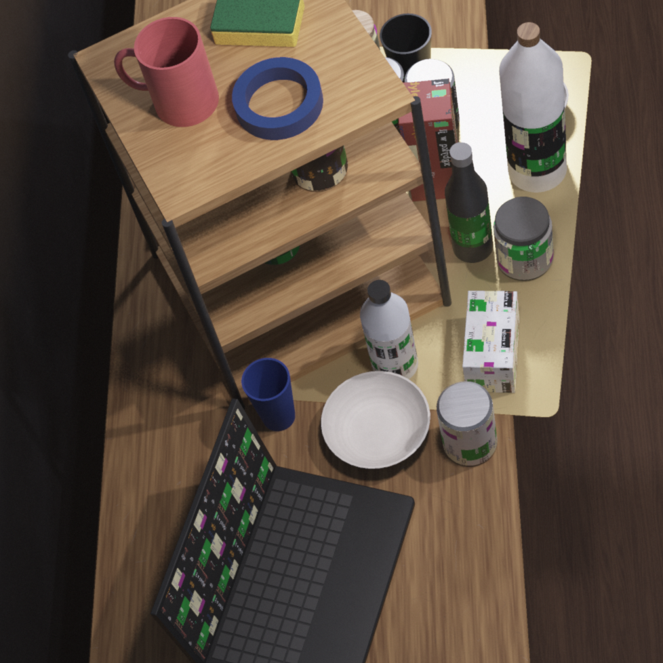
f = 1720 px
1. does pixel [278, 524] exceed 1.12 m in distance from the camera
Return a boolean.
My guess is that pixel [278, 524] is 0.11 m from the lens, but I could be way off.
True
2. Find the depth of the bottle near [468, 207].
Roughly 2.37 m
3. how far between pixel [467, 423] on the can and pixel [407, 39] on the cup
Roughly 0.7 m
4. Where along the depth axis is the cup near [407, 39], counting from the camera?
Roughly 2.64 m
